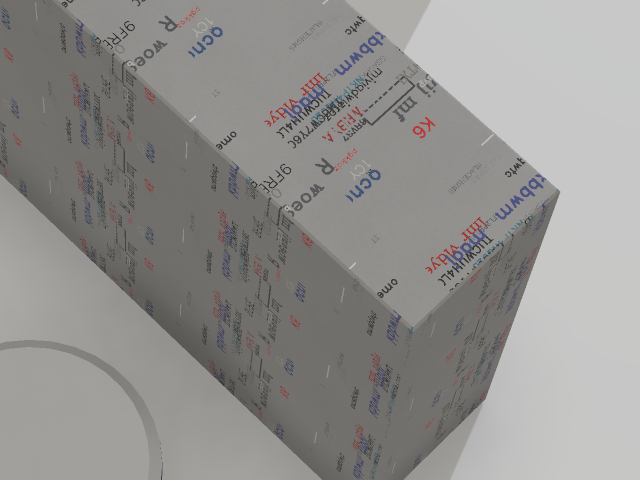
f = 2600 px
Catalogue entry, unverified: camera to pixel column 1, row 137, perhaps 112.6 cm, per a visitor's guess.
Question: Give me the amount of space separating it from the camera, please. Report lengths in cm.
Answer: Approximately 86.3 cm.

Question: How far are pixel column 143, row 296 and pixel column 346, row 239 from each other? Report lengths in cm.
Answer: My estimate is 17.5 cm.

